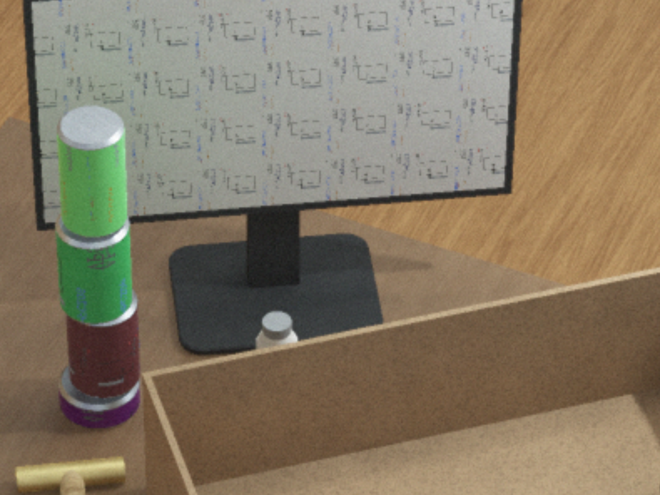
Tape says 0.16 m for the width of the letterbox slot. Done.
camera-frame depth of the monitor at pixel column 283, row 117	3.73 m
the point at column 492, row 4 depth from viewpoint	3.66 m
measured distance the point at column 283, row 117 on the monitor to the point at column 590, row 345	0.39 m
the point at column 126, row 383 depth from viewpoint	3.72 m
